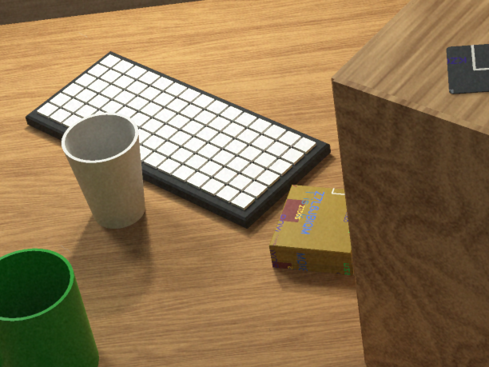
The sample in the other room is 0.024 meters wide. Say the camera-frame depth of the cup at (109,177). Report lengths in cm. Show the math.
True size ~ 6.1 cm
Edge pixels: (74, 173), (140, 167)
Size in pixels = sqrt((140 - 74)**2 + (173 - 167)**2) = 66 px
Focal length ~ 1500 px
Depth = focal length * true size / size in pixels = 1500 * 6.1 / 66 = 138.6 cm
